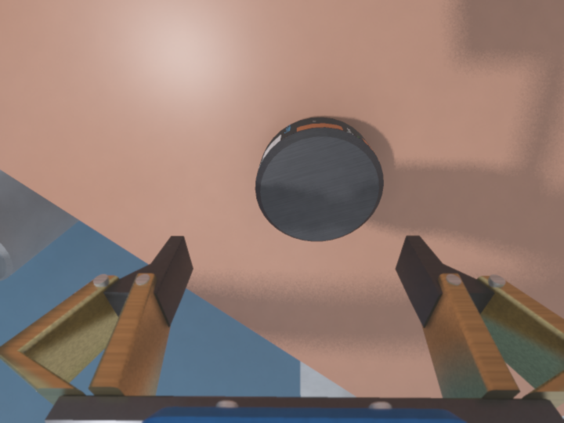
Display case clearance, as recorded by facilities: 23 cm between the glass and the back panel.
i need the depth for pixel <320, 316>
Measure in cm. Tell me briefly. In camera coordinates, pixel <320, 316> has a depth of 29.4 cm.
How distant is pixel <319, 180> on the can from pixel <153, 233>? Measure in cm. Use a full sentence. Measured point to point, pixel <319, 180> on the can and pixel <153, 233> are 16.6 cm apart.
